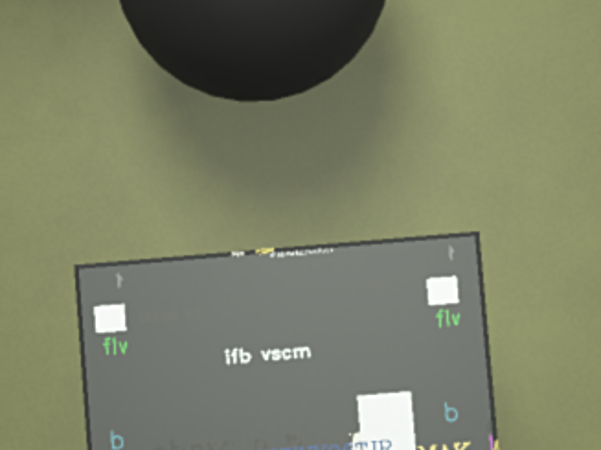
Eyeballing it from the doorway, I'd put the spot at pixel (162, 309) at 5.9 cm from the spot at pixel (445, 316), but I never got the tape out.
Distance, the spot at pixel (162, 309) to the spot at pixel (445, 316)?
approximately 4.5 cm
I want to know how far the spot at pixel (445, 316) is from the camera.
approximately 45 cm
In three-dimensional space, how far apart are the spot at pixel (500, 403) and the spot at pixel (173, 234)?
approximately 7.4 cm
